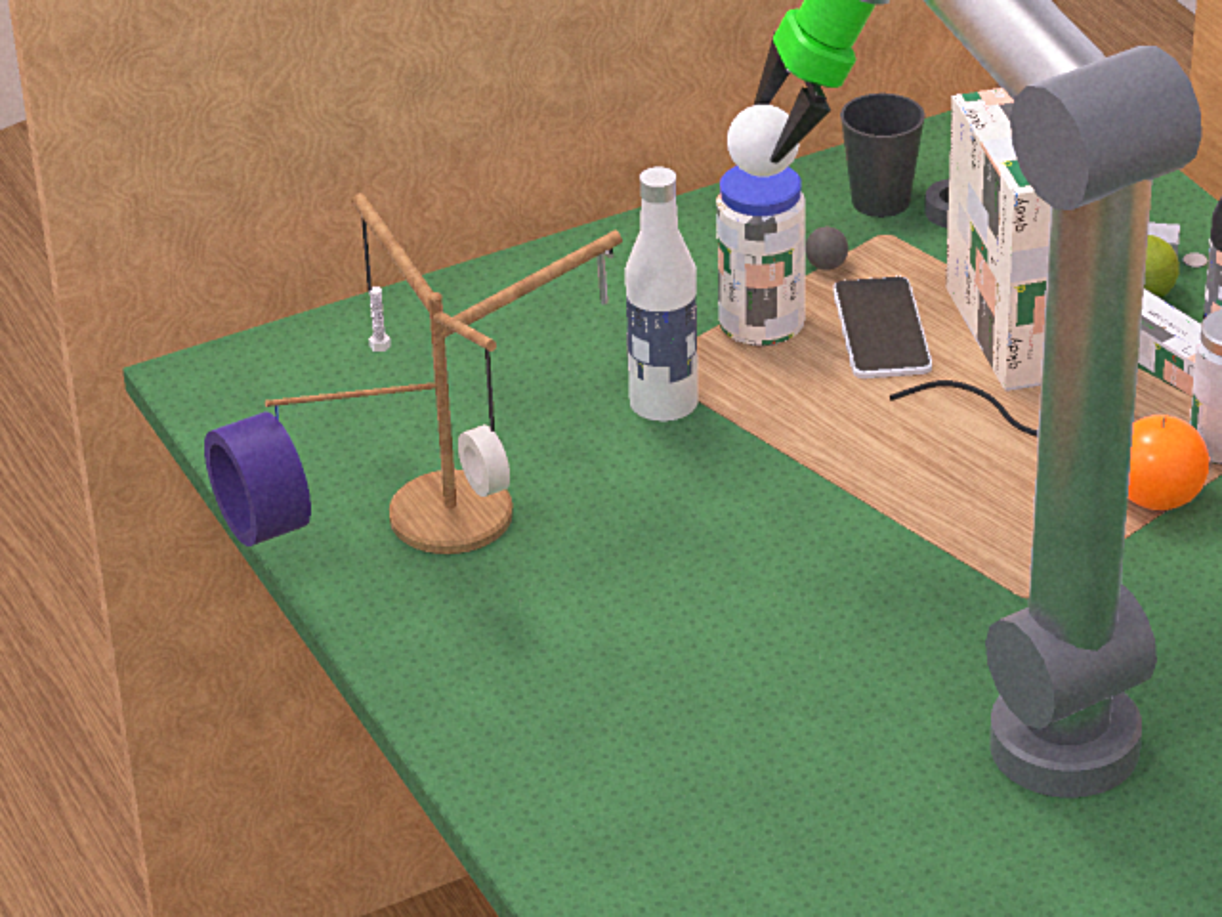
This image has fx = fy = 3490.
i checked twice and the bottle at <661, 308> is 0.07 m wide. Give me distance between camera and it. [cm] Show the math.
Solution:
Real size ≈ 7.0 cm (your figure)
Edge pixels: (626, 294), (695, 293)
Apparent size = √((695 - 626)² + (294 - 293)²) = 69 px
Depth = focal length × real size / apparent size = 3490 × 7.0 / 69 = 354.1 cm
